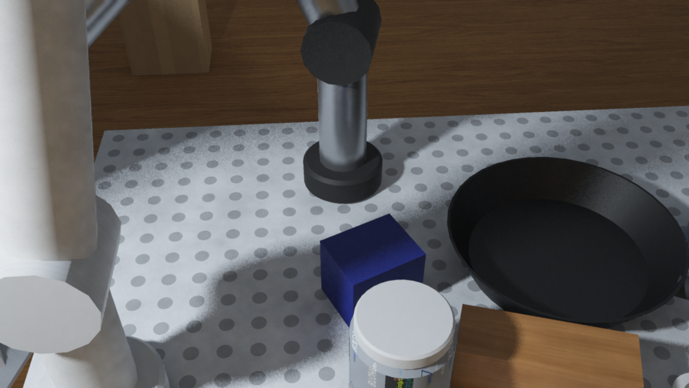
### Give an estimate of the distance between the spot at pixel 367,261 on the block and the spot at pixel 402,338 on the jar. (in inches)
5.1

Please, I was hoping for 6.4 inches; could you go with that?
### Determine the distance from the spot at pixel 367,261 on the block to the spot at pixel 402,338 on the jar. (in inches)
5.1

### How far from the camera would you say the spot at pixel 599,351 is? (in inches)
23.1

